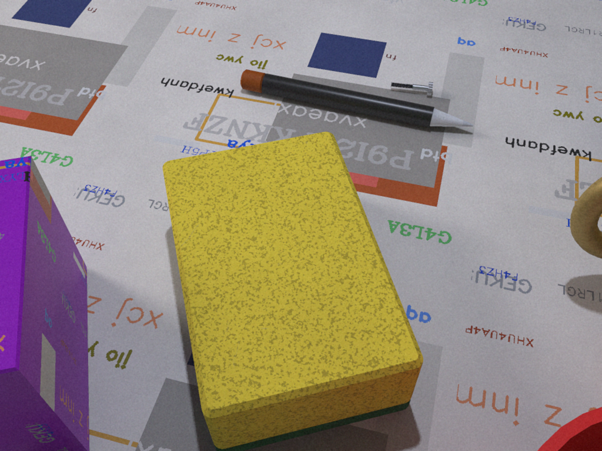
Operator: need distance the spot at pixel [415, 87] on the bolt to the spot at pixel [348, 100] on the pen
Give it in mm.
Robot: 40 mm.
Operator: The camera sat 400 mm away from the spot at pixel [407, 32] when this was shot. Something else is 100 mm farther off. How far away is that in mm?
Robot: 500 mm.
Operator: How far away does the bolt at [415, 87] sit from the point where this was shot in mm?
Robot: 361 mm.
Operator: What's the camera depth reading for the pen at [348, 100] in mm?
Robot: 348 mm.
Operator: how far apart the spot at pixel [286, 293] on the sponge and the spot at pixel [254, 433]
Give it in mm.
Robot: 52 mm.
